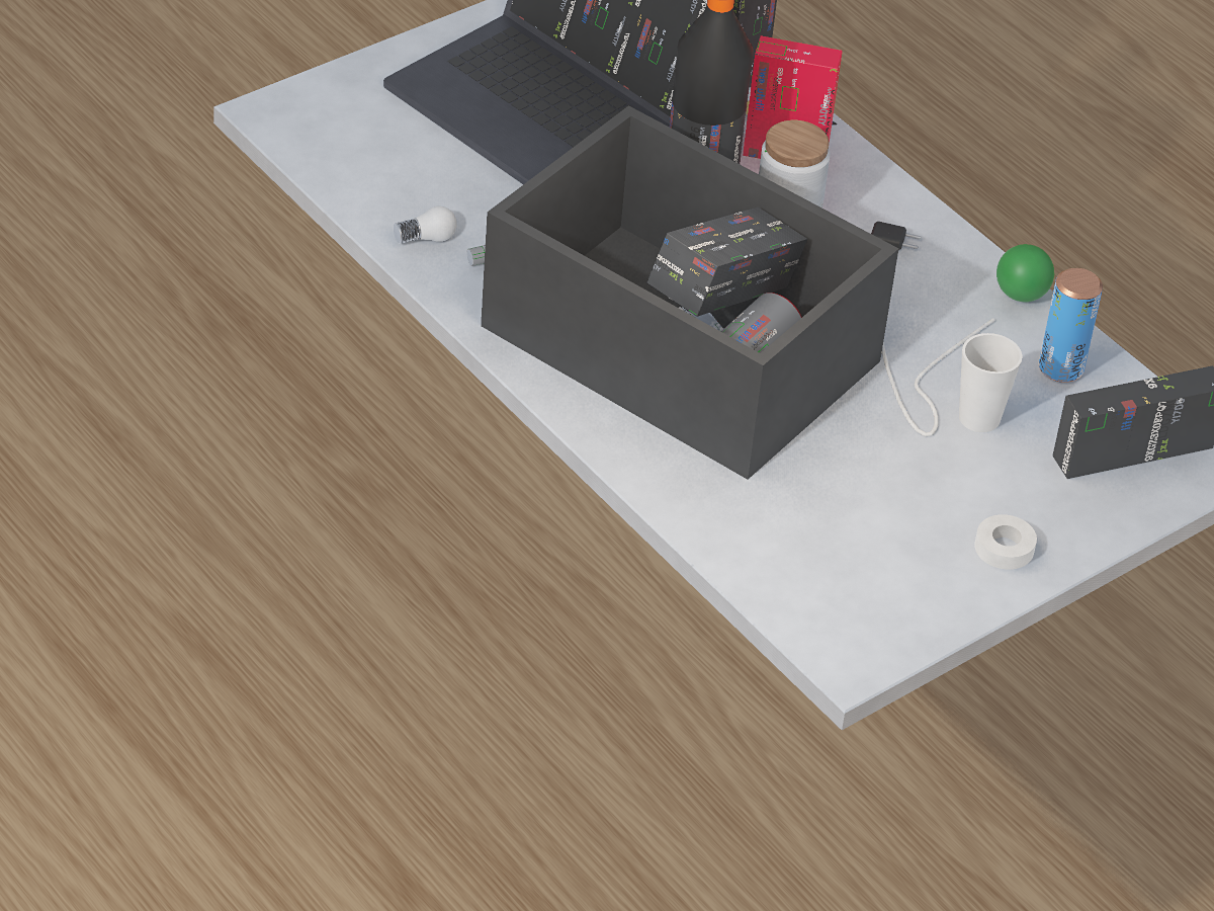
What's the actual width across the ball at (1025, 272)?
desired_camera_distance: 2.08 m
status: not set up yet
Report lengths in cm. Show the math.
Depth ≈ 392.2 cm
Opposite edges: (996, 272), (1053, 272)
Span in pixels = 1053 - 996 = 57 px
Focal length ≈ 3370 px
True span = depth × span in pixels / focal length = 392.2 × 57 / 3370 = 6.6 cm
